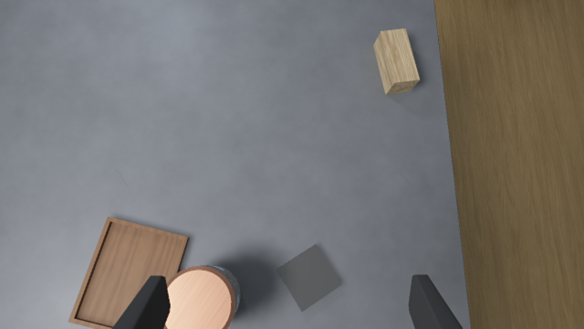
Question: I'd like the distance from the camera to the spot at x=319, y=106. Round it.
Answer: 22 in

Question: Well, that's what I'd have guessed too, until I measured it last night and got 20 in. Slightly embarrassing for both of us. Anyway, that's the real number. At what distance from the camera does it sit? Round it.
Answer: 20 in

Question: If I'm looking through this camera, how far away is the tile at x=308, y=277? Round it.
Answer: 18 in

